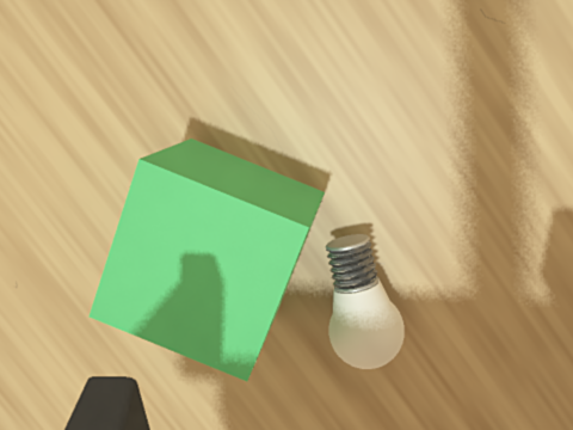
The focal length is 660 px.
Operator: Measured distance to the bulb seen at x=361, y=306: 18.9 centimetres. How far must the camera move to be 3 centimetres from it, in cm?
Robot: 15.9 centimetres.
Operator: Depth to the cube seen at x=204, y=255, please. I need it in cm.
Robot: 16.5 centimetres.
